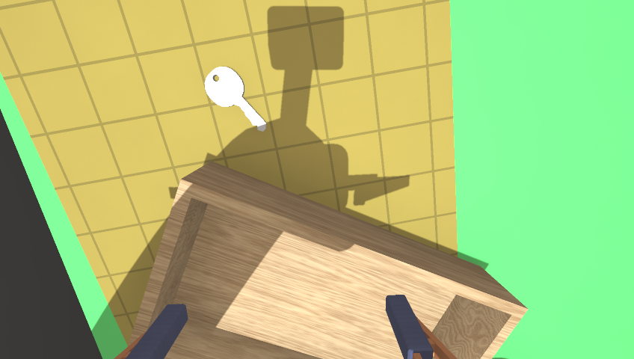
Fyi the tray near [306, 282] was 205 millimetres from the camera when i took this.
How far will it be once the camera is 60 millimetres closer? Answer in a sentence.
It works out to 145 millimetres.
